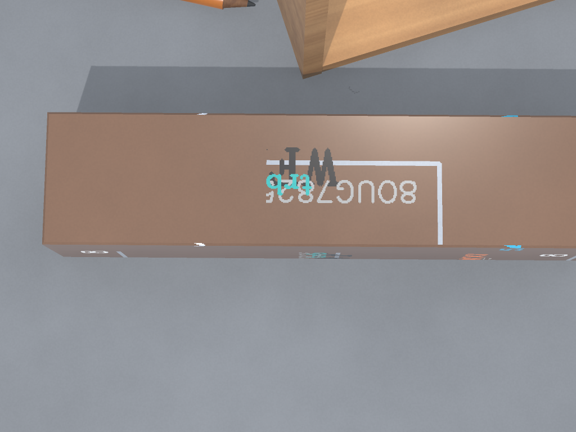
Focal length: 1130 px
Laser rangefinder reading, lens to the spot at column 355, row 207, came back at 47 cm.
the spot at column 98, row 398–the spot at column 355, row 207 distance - 15 cm
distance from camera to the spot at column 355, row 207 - 47 cm
